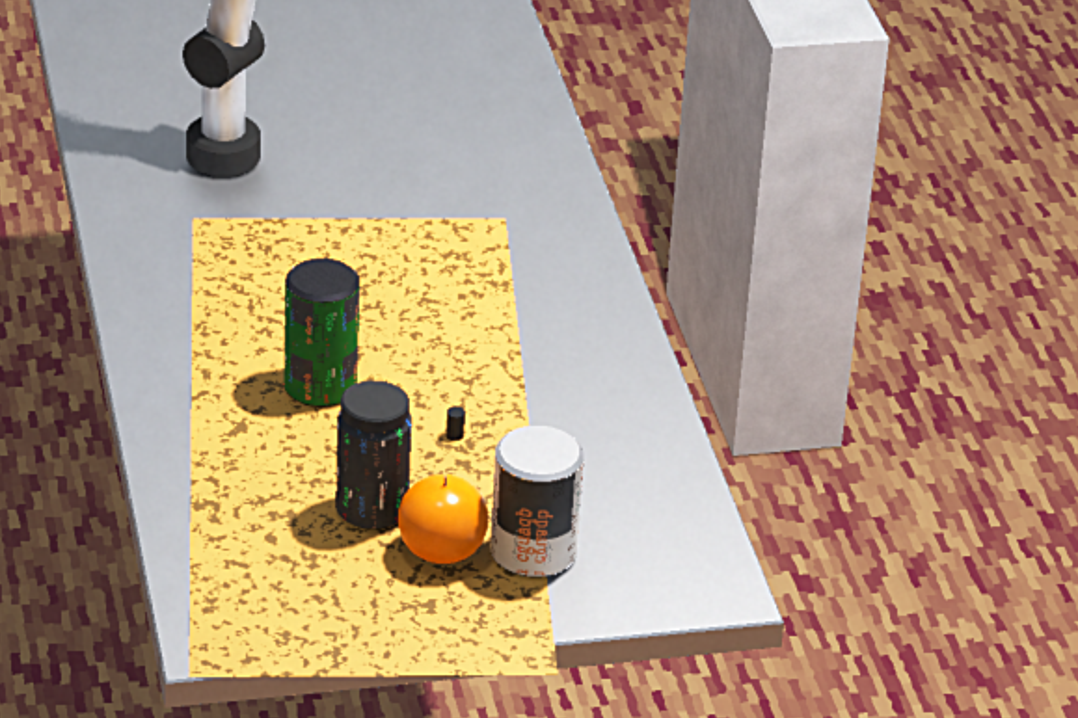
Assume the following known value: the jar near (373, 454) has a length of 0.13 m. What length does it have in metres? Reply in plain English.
0.13 m end to end.
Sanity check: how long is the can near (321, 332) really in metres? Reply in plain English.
It's 0.13 m long.
